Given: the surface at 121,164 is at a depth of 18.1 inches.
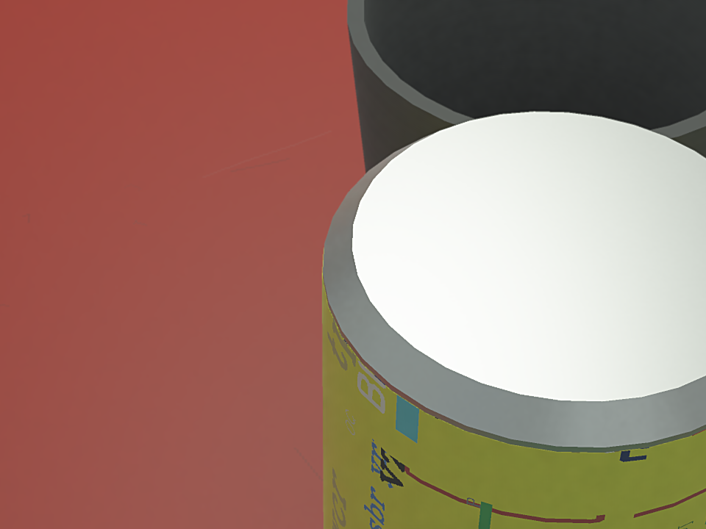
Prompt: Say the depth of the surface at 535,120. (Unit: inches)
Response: about 10.2 inches

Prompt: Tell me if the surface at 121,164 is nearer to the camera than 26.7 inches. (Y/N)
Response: Y

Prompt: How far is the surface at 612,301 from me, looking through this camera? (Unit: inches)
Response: about 8.9 inches

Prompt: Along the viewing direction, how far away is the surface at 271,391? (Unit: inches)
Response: about 15.6 inches

